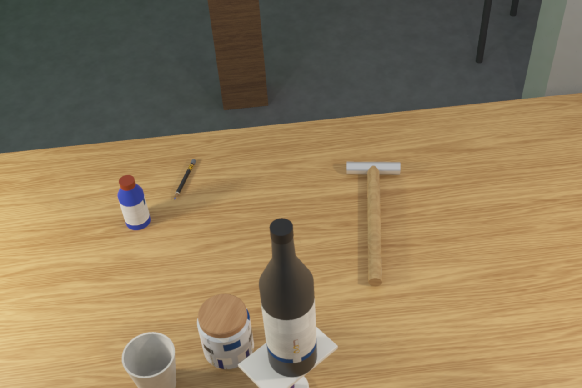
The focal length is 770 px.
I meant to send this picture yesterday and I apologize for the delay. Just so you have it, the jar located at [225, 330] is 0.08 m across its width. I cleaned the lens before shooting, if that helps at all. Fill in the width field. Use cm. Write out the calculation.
Physical size = 8.0 cm (your figure)
No estimate is needed, so the answer is 8.0 cm.
